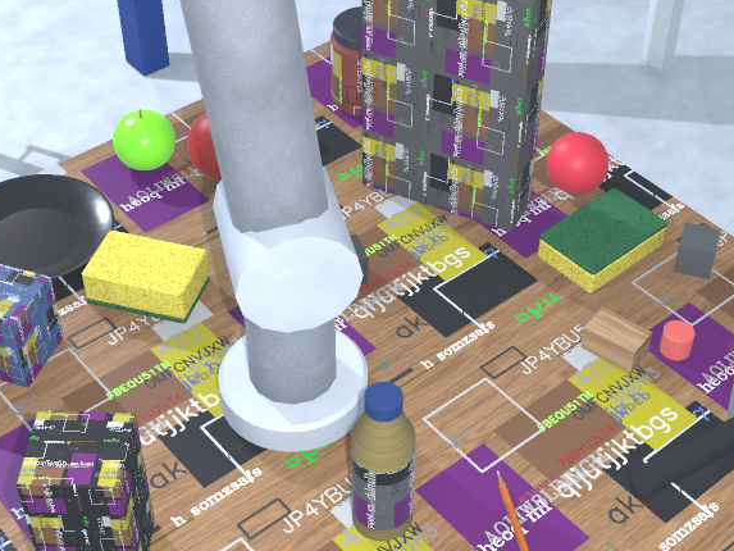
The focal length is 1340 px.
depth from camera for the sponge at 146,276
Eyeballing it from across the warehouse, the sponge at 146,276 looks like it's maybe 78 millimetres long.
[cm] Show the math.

Actual span ≈ 11.4 cm
Endpoints: (88, 263), (204, 289)
Span in pixels = sqrt((204 - 88)^2 + (289 - 263)^2) = 119 px
Distance from the camera = focal length * actual span / span in pixels = 1340 * 11.4 / 119 = 128.4 cm
